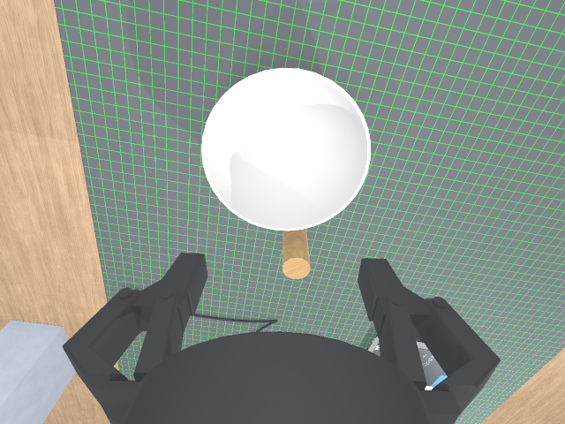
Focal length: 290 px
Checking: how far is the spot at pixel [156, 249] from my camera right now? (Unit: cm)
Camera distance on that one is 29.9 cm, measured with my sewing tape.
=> 29.9
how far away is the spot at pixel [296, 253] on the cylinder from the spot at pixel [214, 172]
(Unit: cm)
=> 8.9
